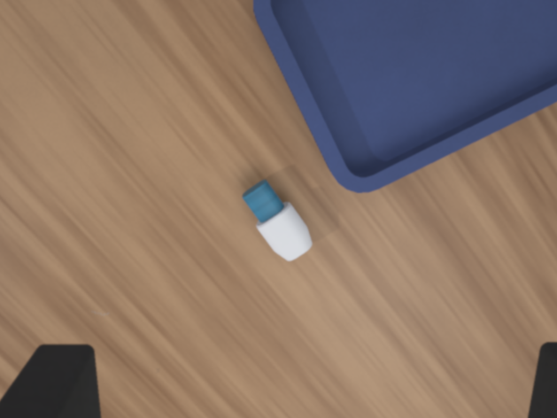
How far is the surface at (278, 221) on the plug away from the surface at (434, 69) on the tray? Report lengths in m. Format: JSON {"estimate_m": 0.075}
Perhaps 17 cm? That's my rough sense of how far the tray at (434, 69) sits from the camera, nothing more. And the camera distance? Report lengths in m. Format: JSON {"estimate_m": 0.187}
